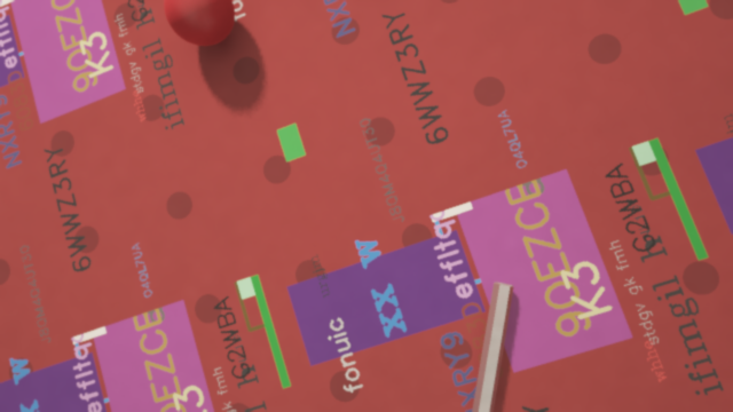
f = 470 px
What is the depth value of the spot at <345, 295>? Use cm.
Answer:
19 cm
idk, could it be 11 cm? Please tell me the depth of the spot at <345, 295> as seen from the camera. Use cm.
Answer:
19 cm
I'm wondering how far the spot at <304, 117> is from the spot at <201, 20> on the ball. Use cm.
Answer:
6 cm
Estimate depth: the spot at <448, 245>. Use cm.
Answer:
19 cm
